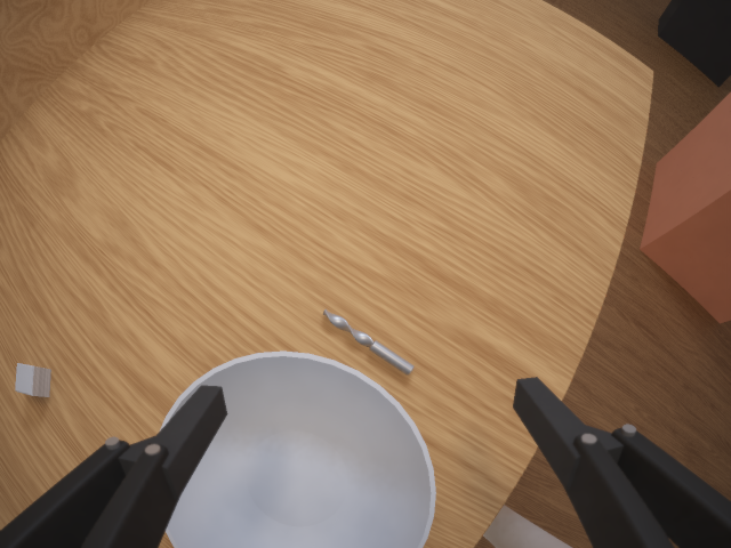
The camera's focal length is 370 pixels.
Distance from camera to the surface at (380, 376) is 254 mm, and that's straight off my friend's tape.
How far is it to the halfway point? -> 127 mm
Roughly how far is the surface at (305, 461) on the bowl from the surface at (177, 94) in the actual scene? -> 371 mm
